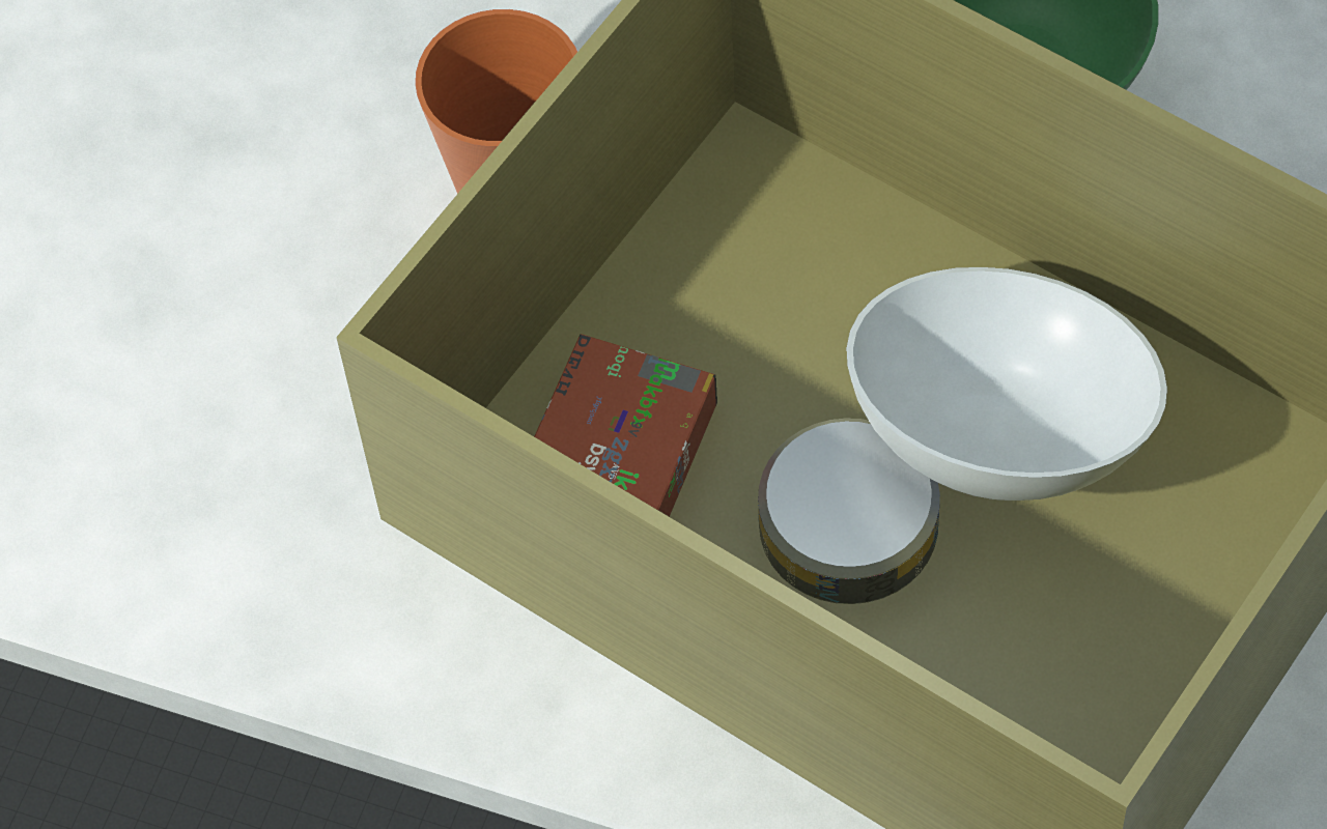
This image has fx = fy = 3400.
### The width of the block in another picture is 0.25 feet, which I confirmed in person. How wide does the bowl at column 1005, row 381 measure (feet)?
Roughly 0.5 feet.

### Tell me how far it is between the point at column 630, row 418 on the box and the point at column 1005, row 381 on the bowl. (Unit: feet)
Roughly 0.6 feet.

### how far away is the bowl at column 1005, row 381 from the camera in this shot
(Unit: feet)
Roughly 5.4 feet.

